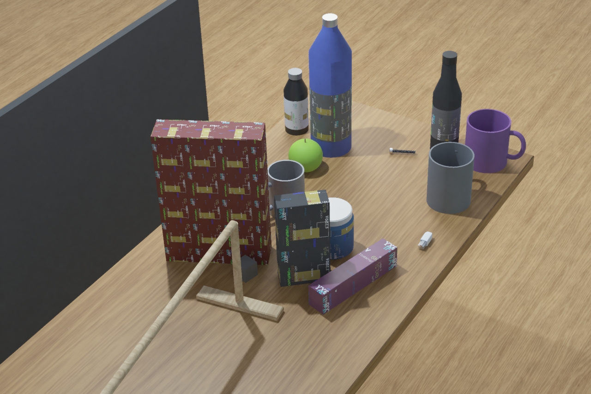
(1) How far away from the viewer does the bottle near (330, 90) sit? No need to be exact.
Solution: 2.3 m
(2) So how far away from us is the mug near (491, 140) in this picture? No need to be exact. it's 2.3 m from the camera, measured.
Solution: 2.3 m
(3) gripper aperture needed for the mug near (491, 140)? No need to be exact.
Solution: 0.1 m
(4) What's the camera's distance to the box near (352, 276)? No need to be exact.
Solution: 2 m
